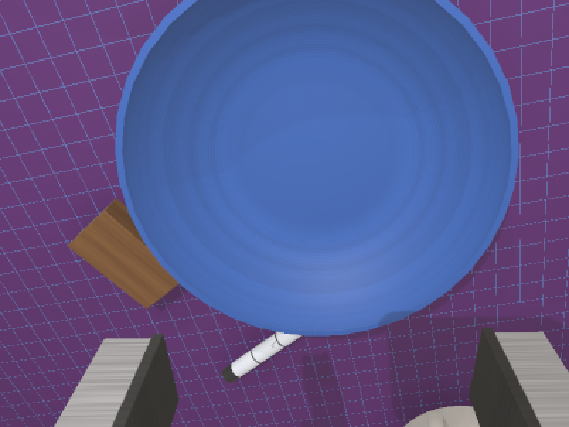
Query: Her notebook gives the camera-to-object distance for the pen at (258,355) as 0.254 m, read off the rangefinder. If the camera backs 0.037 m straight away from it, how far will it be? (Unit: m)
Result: 0.291 m
